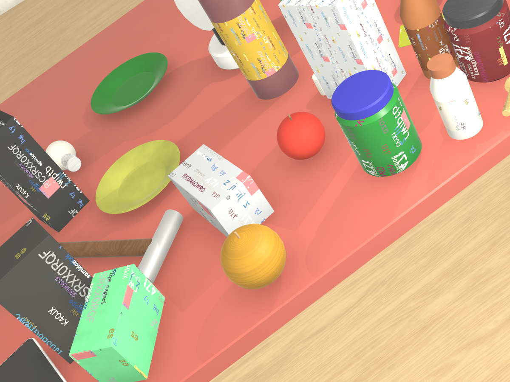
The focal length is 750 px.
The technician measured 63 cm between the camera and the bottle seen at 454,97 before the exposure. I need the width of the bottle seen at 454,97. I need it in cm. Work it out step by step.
Distance ≈ 63.0 cm (your figure)
Edge pixels: (435, 103), (470, 89)
Size in pixels = sqrt((470 - 435)^2 + (103 - 89)^2) = 38 px
Real size = distance * size in pixels / focal length = 63.0 * 38 / 750 = 3.2 cm
